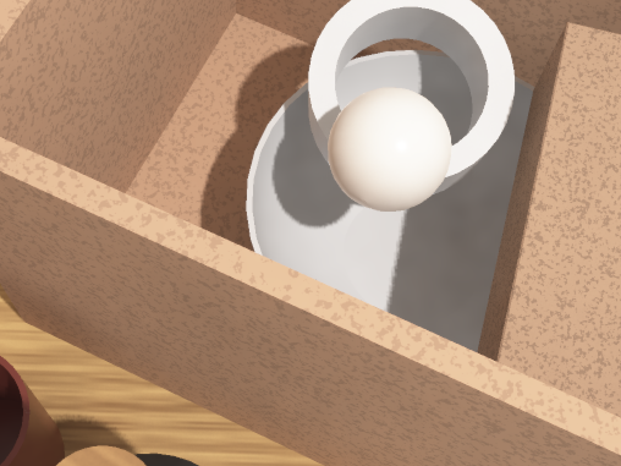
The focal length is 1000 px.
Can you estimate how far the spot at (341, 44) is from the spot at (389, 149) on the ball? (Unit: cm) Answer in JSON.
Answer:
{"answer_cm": 8.8}
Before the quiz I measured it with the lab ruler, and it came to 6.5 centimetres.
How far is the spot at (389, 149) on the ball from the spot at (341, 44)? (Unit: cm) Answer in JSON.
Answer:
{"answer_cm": 6.5}
